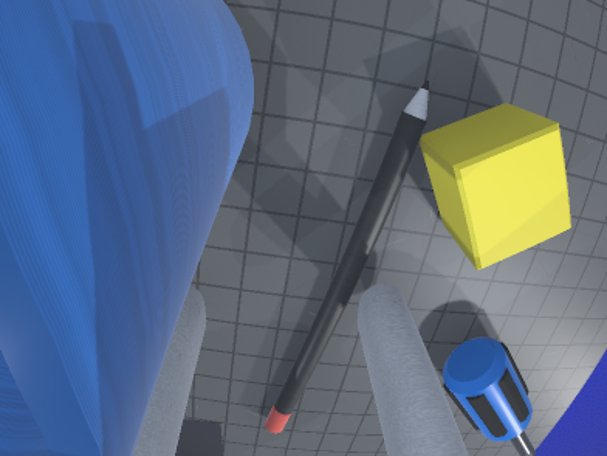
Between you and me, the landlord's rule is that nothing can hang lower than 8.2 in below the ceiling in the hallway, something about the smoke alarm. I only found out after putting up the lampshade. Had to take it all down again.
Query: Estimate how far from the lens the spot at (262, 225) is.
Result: 4.6 in
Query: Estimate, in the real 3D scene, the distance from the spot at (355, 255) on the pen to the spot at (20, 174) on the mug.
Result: 4.2 in
